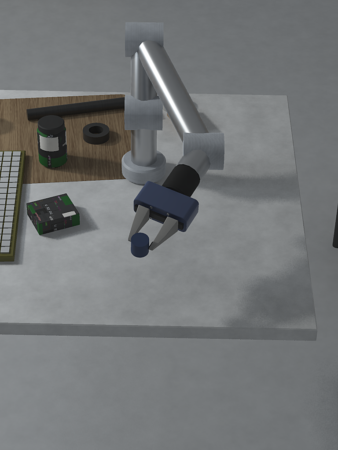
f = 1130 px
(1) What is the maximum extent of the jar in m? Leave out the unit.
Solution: 0.11
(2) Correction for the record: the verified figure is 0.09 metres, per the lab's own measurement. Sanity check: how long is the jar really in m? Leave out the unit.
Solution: 0.09
